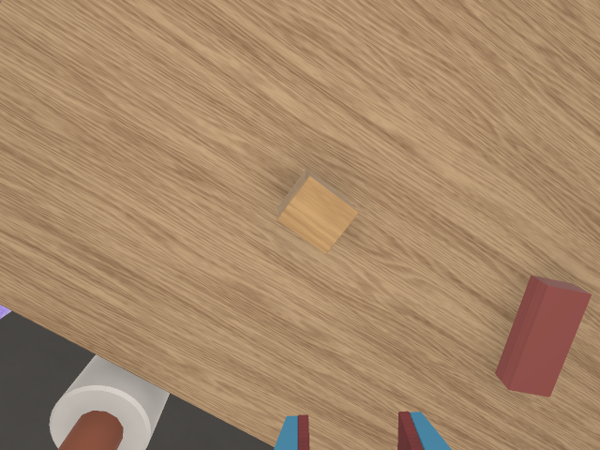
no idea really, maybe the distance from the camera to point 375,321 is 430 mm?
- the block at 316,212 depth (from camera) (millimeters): 307
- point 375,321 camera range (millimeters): 382
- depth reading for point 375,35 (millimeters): 324
